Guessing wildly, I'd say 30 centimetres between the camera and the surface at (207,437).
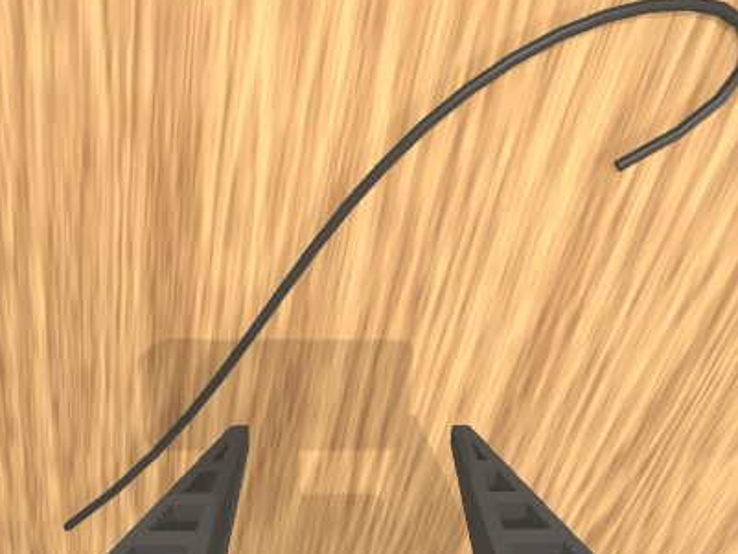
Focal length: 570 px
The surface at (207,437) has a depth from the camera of 21.8 centimetres.
